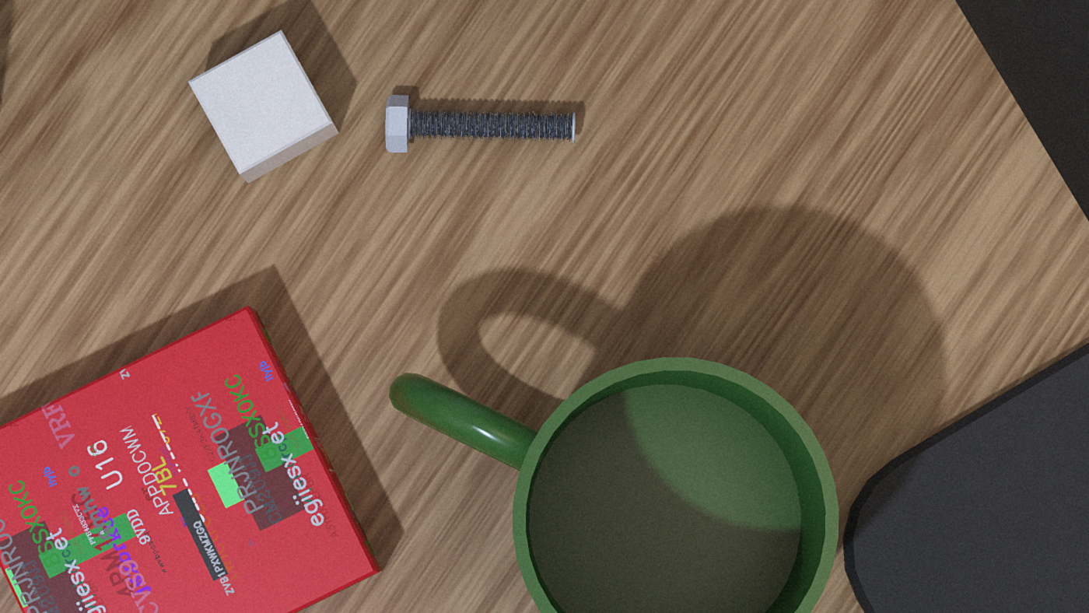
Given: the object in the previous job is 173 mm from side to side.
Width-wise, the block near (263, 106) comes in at 26 mm.
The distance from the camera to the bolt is 919 mm.
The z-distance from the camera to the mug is 918 mm.
